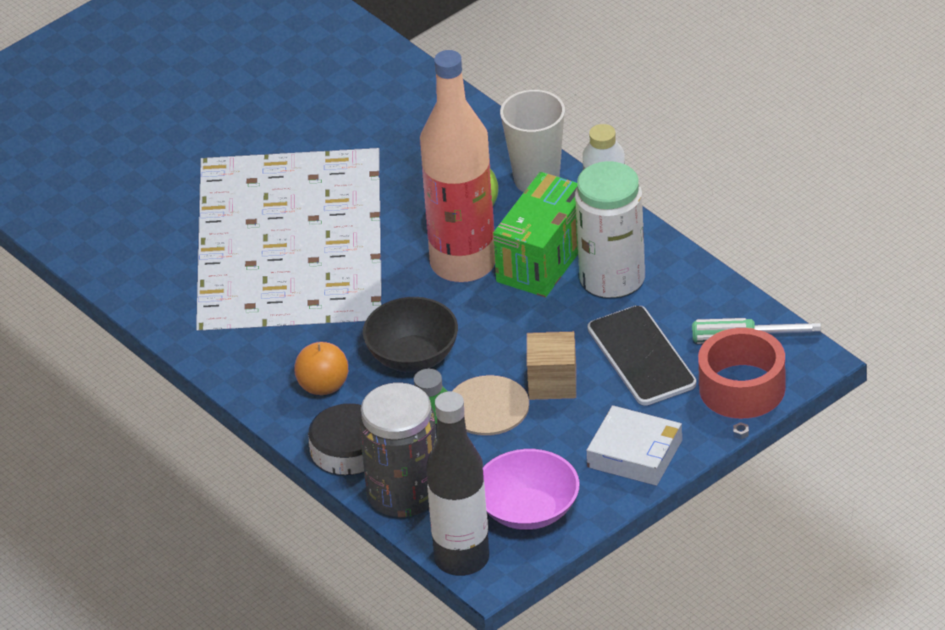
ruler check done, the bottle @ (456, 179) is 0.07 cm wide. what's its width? 0.07 cm can't be right. It looks like about 0.07 m.
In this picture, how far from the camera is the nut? It's 5.27 m away.
